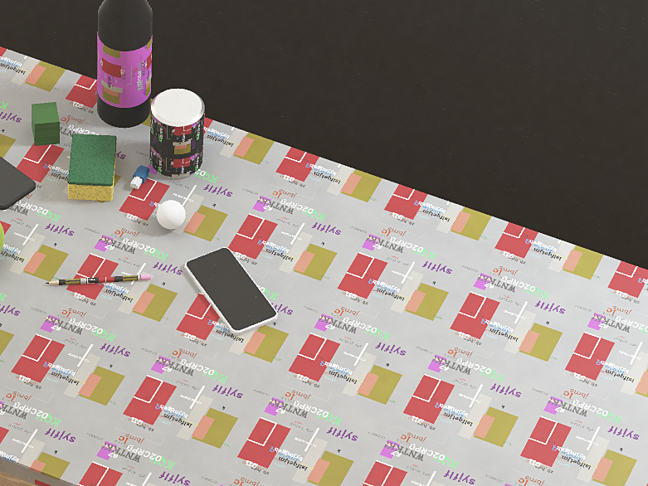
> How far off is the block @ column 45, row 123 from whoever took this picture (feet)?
About 15.7 feet
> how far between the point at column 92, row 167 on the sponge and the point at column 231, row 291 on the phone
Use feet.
About 0.9 feet
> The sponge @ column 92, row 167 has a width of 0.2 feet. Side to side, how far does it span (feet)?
0.2 feet
